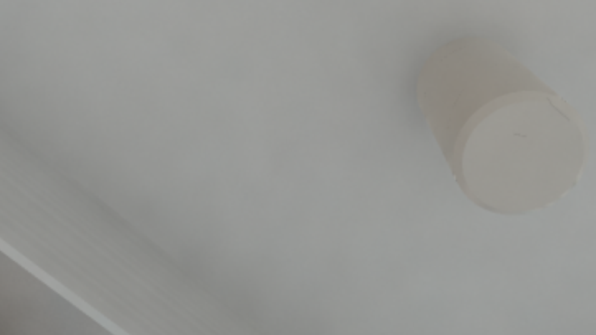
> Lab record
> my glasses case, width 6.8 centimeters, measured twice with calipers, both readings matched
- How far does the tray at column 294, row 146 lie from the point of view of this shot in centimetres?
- 16.4 cm.
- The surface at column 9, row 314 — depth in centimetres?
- 18.7 cm.
